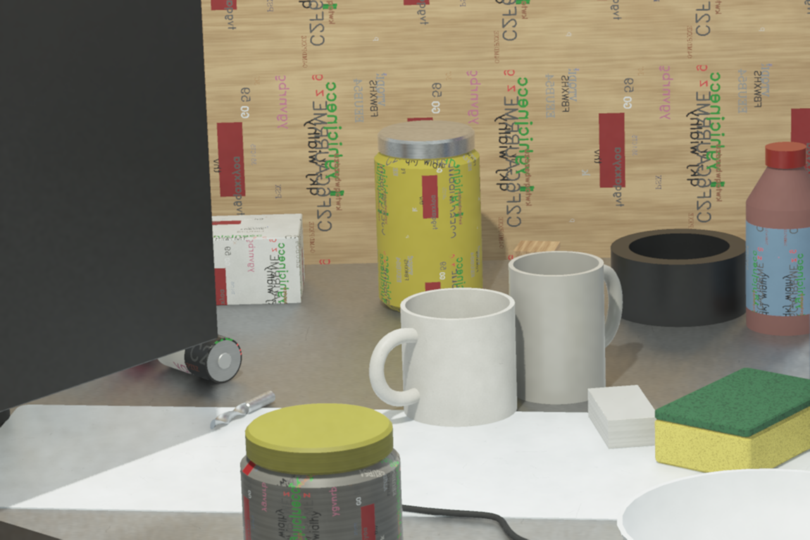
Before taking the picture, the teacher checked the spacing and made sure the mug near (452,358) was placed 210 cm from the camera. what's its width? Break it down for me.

Distance from the camera = 210.0 cm (given)
Opposite edges: (370, 359), (515, 356)
Size in the image = √((515 − 370)² + (359 − 356)²) = 145 px
Focal length ≈ 3140 px
Actual size = distance from the camera × size in the image ÷ focal length = 210.0 × 145 ÷ 3140 = 9.7 cm
